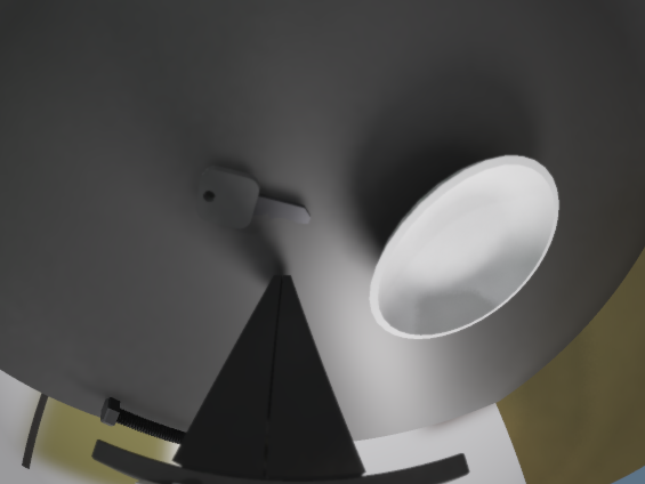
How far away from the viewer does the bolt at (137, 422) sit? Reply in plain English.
Relative to the camera, the bolt at (137, 422) sits at a depth of 7.7 inches.
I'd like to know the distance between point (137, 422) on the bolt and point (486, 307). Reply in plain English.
Straight-line distance, point (137, 422) on the bolt to point (486, 307): 13.5 inches.
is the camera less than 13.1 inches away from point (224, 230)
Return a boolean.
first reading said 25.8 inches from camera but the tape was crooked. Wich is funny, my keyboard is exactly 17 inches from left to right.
True.
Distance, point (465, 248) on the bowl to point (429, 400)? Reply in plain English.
The distance from point (465, 248) on the bowl to point (429, 400) is 9.9 inches.
